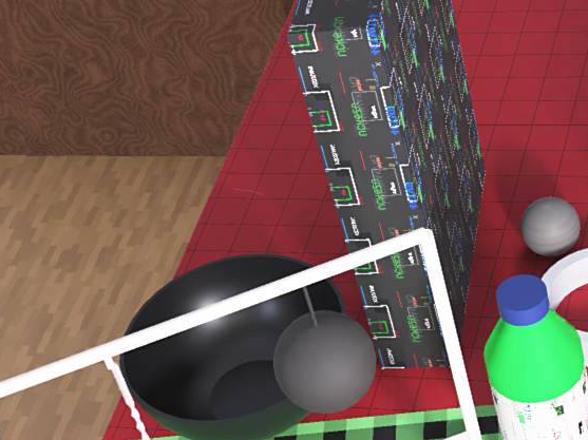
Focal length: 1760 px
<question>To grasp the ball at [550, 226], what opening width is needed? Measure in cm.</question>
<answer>Close to 4.2 cm.</answer>
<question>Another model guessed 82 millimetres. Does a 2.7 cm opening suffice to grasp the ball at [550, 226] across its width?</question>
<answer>Nope.</answer>
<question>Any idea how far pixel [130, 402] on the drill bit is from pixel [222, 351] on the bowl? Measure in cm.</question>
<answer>They're about 32.1 cm apart.</answer>
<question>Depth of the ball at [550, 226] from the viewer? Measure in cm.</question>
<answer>124.6 cm.</answer>
